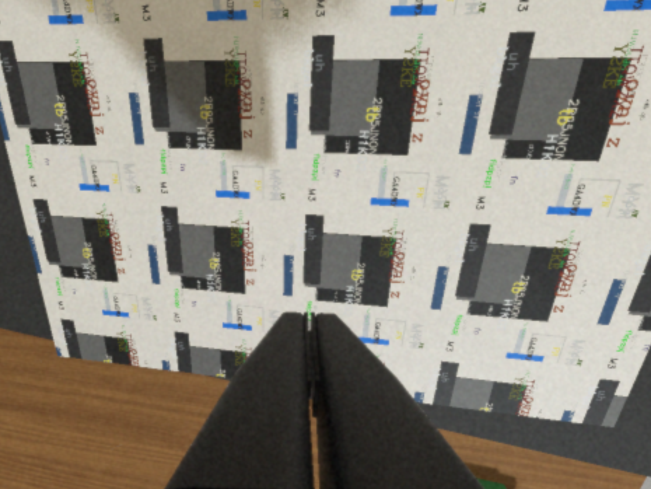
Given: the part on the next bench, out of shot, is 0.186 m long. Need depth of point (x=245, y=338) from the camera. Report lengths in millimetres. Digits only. 199
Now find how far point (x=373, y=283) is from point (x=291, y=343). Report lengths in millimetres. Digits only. 83
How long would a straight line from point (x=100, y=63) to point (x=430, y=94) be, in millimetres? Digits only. 136
